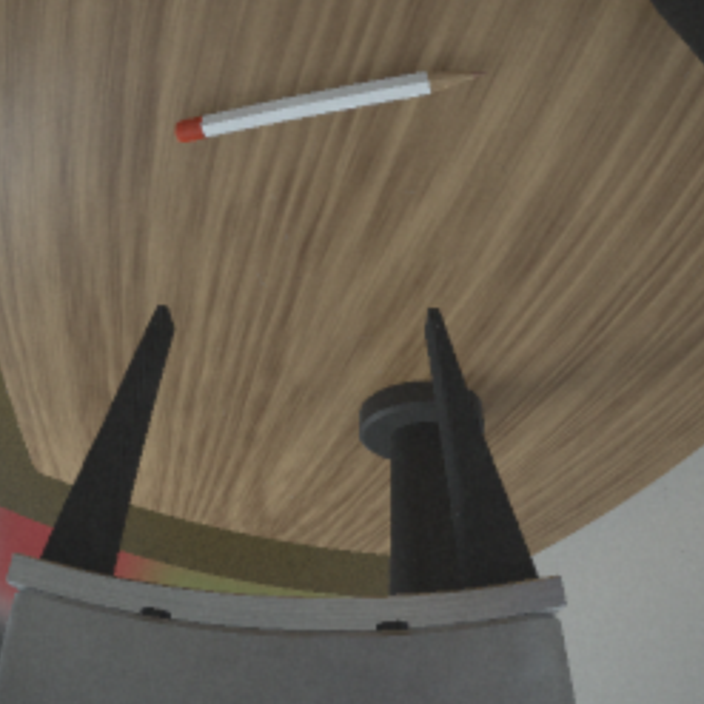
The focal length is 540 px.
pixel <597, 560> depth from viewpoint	61 centimetres
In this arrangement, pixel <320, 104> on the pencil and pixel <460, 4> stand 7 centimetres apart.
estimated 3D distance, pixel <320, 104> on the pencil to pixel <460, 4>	7 centimetres
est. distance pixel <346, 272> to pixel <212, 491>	35 centimetres
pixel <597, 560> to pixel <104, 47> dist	72 centimetres
